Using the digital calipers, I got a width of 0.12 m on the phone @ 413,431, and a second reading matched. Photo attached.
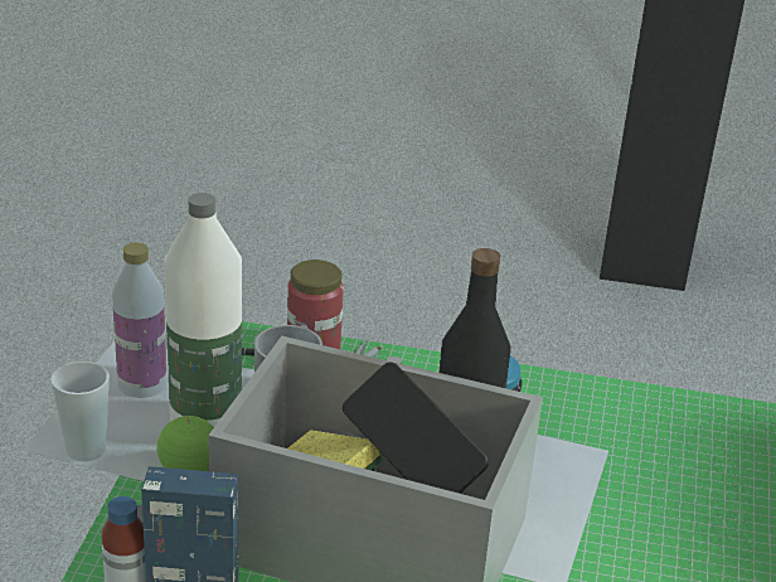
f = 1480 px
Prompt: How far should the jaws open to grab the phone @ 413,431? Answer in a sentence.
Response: In reality, the phone @ 413,431 is 0.12 m wide.

